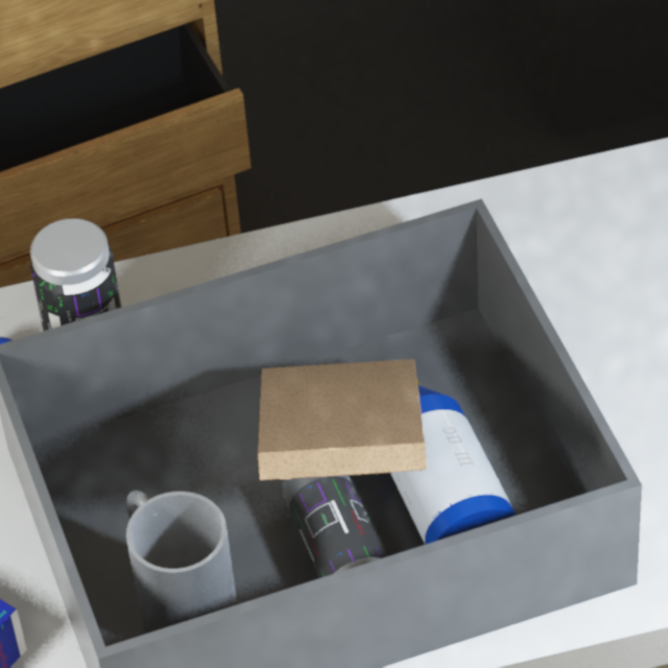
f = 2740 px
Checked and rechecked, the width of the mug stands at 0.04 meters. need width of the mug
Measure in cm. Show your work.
True size = 4.0 cm (your figure)
There's nothing to calculate: the width is 4.0 cm.
